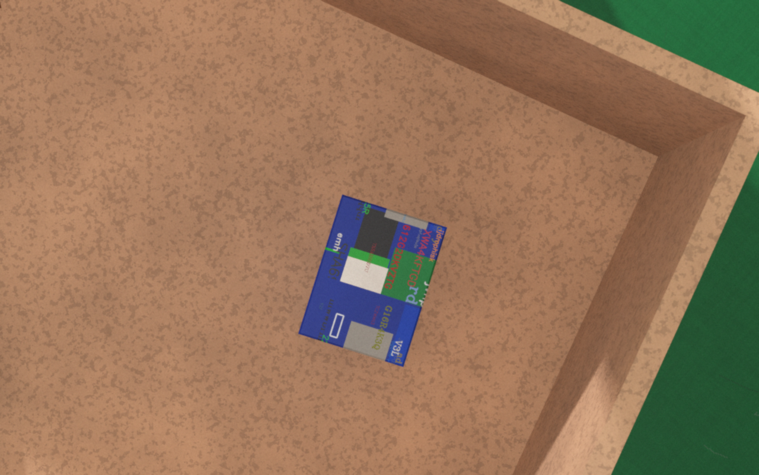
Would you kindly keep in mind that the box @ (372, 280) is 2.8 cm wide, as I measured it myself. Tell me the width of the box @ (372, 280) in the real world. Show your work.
Physical size ~ 2.8 cm (given)
So the width is 2.8 cm.
